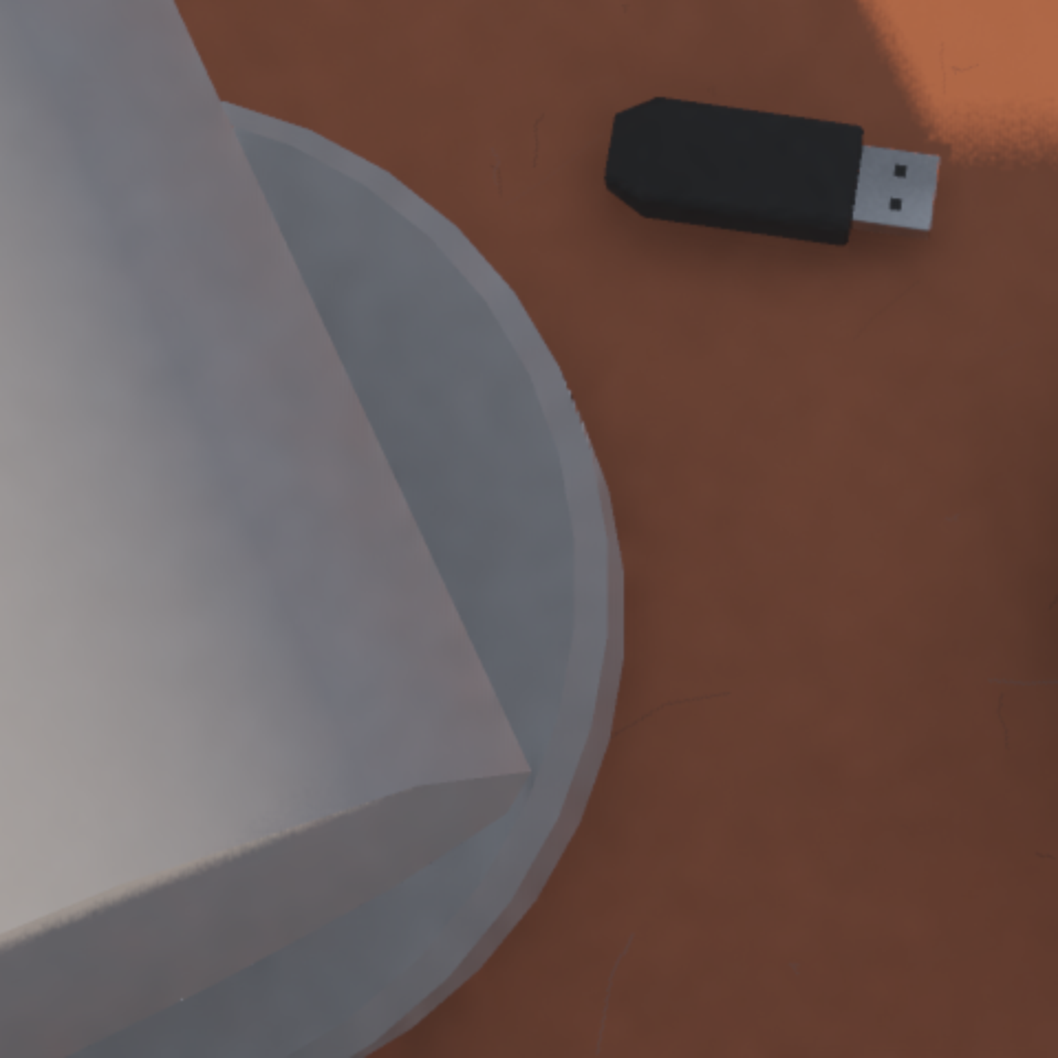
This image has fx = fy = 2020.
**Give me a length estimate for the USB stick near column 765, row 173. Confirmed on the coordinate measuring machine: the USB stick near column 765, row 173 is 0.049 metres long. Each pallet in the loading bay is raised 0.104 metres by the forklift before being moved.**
0.049 metres.

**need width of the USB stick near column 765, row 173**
0.018 metres.

